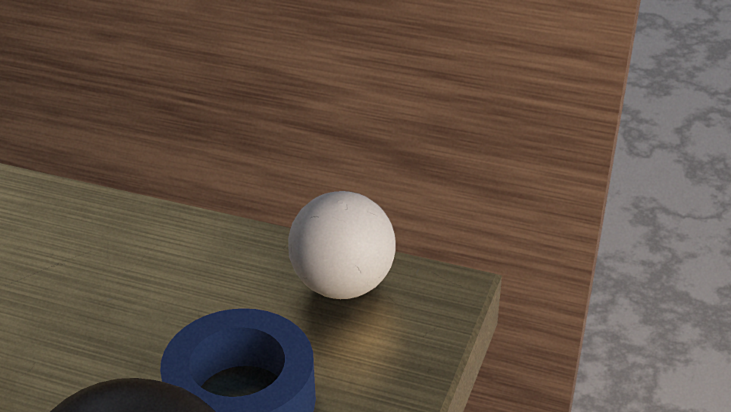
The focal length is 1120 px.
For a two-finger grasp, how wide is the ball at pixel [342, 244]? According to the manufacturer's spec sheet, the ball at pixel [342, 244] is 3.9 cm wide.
3.9 cm, going by the figure you gave.
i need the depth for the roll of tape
The camera is 39.4 cm from the roll of tape.
